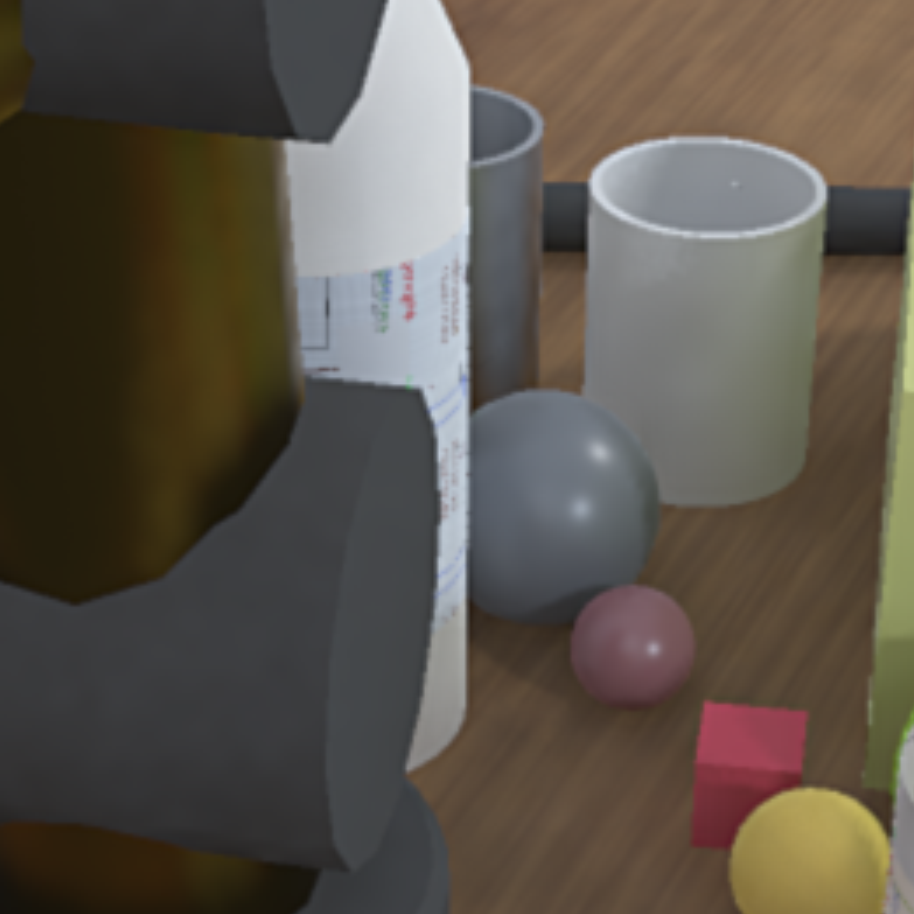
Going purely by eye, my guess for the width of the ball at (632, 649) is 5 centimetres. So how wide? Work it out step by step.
Depth ~ 76.4 cm
Endpoints: (578, 620), (687, 675)
Size in pixels = sqrt((687 - 578)**2 + (675 - 620)**2) = 122 px
Focal length ~ 2840 px
Real size = depth * size in pixels / focal length = 76.4 * 122 / 2840 = 3.3 cm
